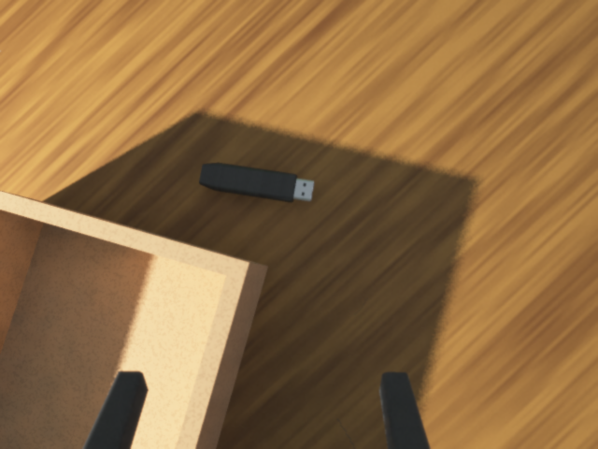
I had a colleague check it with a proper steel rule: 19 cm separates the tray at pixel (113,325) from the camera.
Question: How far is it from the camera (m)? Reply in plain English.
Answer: The depth is 0.19 m.

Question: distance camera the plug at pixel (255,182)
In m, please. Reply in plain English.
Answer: It's 0.187 m away.

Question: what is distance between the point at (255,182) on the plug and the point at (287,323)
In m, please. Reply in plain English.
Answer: I get 0.055 m.

